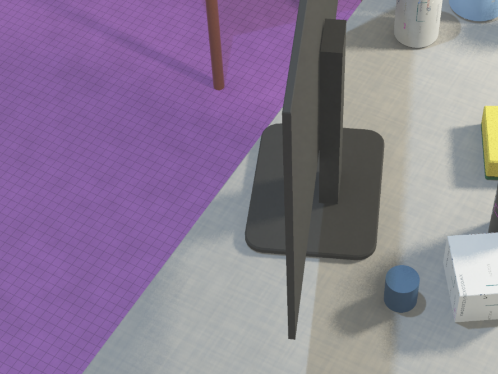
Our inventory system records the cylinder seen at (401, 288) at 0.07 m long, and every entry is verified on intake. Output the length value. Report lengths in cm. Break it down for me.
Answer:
True size: about 7.0 cm (given)
No estimate is needed, so the answer is 7.0 cm.
